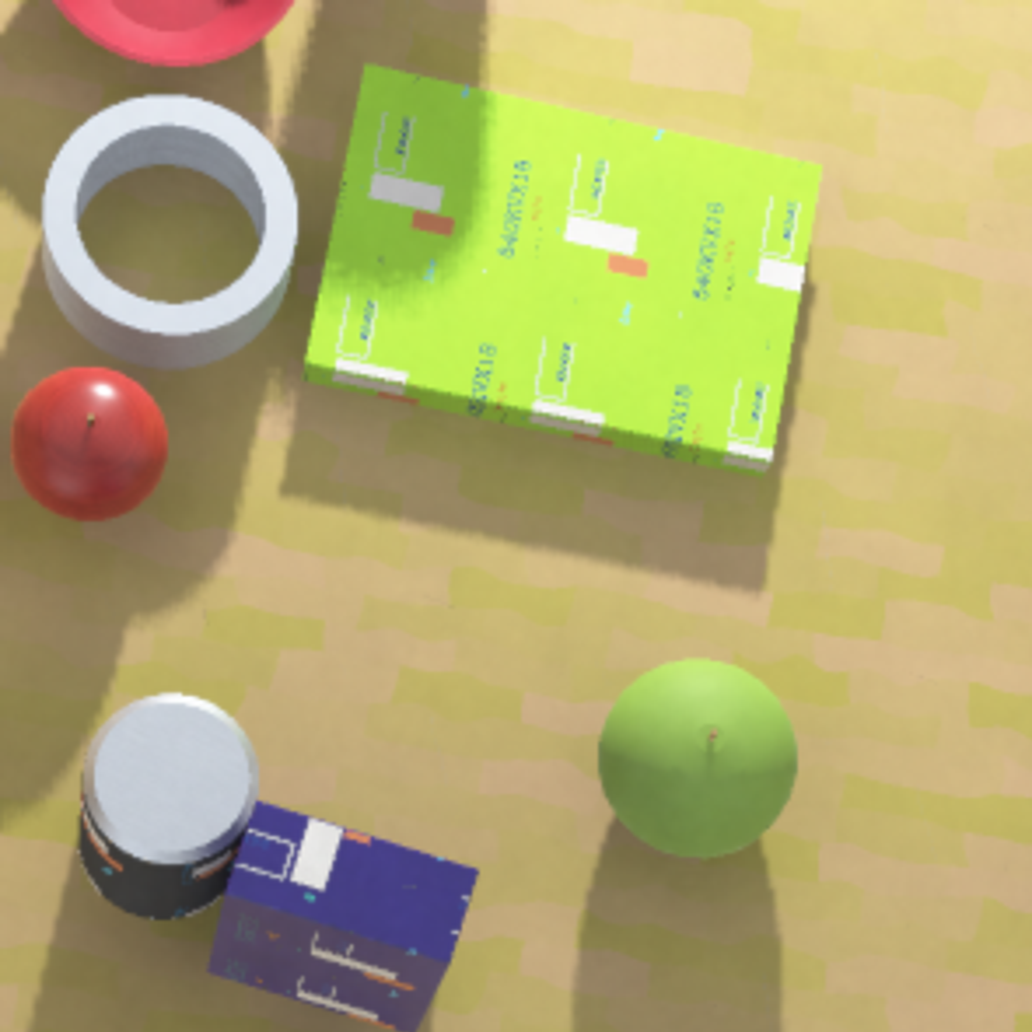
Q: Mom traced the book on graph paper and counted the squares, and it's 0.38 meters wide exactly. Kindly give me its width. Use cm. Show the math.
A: Physical size = 38.0 cm (your figure)
There's nothing to calculate: the width is 38.0 cm.
